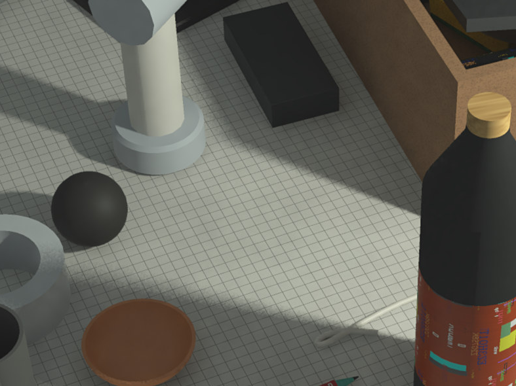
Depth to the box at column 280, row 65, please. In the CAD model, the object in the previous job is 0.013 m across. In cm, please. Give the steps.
Actual span ≈ 7.4 cm
Edges: (247, 82), (313, 46)
Span in pixels = √((313 - 247)² + (82 - 46)²) = 75 px
Focal length ≈ 1690 px
Distance = focal length × actual span / span in pixels = 1690 × 7.4 / 75 = 166.7 cm
